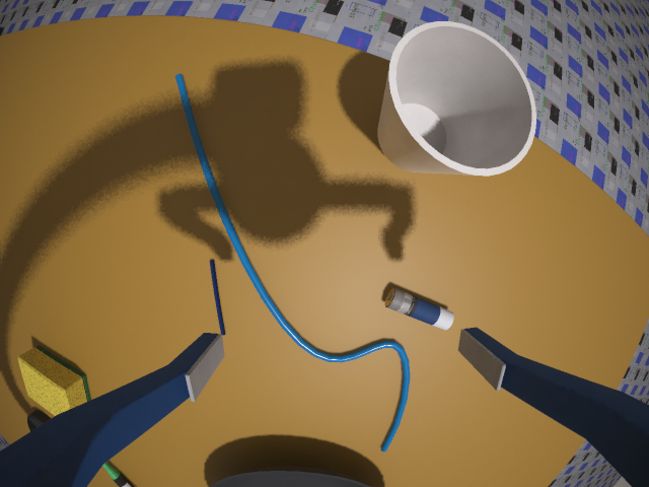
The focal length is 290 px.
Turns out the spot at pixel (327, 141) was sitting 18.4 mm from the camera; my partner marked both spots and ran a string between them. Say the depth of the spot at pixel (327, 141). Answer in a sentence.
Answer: About 18.4 centimeters, going by the photo. Is 18.4 mm a typo?
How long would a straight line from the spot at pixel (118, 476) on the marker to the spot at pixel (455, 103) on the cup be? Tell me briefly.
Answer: About 51.5 centimeters, straight-line.
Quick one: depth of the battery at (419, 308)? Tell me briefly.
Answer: 18.3 centimeters from the camera.
